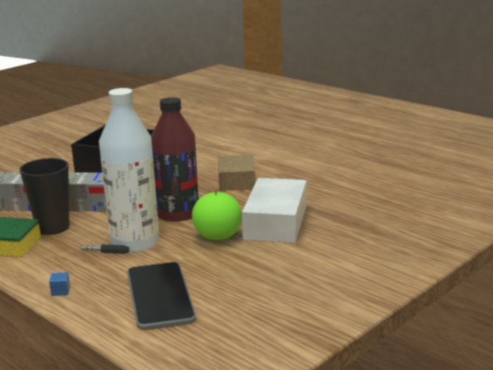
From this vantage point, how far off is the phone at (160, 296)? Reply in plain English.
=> Looks like 0.919 meters.
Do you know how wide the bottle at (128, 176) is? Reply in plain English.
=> It measures about 0.067 meters.
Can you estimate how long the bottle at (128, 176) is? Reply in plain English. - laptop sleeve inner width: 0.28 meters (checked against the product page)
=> Roughly 0.22 meters at its longest.
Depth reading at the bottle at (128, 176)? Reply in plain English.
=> Somewhere near 0.999 meters.
